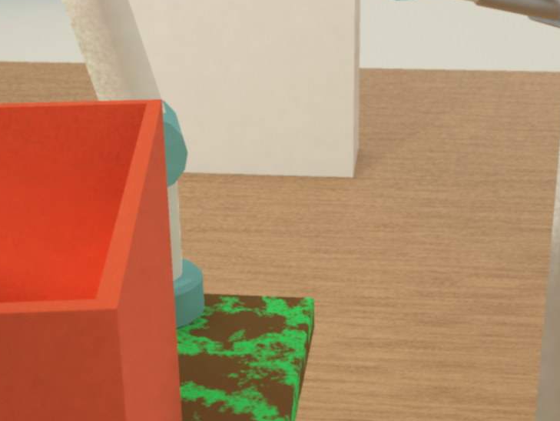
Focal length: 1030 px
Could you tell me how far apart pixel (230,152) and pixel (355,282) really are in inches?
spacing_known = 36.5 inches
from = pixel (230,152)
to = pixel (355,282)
36.5 inches
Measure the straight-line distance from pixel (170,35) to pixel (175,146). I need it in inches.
roughly 105.3 inches
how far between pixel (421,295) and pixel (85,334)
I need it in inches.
roughly 91.7 inches
